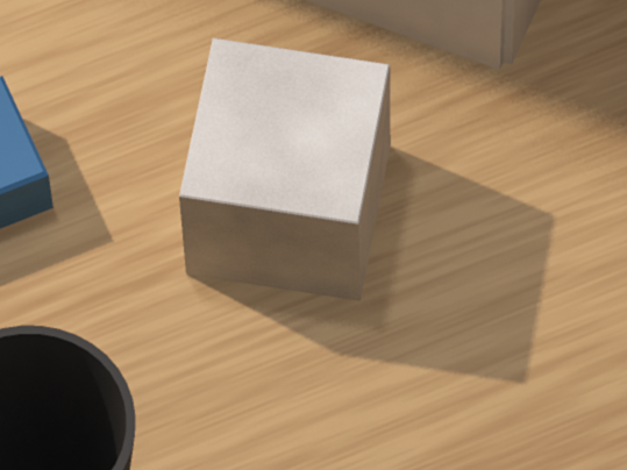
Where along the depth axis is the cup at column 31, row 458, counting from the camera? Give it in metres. 1.78 m
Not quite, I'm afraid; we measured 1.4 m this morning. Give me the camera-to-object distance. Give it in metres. 1.4 m
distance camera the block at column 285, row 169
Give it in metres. 1.4 m
